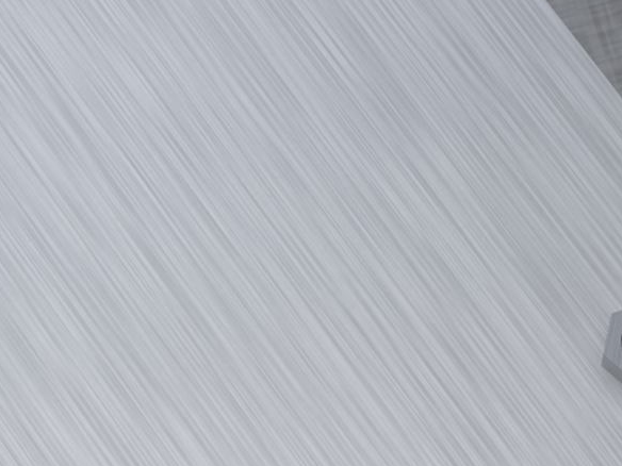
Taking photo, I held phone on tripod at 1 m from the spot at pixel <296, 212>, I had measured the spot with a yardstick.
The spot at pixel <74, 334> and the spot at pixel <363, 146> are 0.1 m apart.
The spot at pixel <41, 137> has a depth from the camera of 1 m.
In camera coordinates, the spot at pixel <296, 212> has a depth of 1 m.
